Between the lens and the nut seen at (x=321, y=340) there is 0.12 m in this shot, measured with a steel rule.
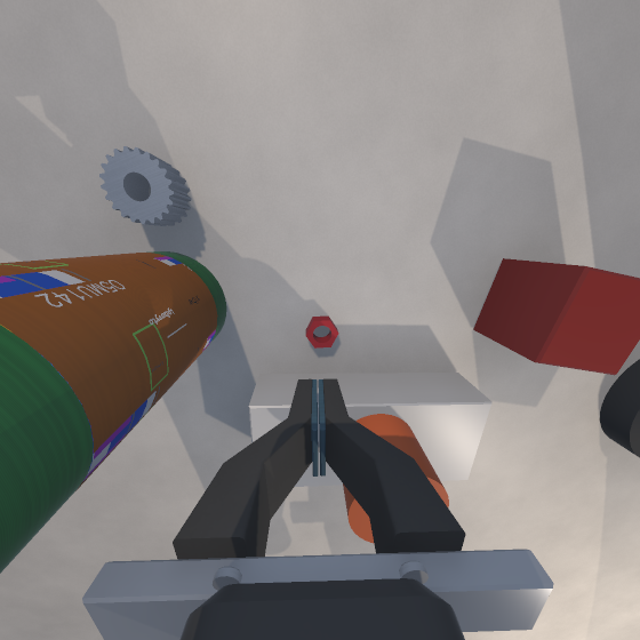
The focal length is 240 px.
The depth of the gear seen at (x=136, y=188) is 0.091 m.
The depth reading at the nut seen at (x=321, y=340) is 0.12 m.
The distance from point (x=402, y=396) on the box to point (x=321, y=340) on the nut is 0.047 m.
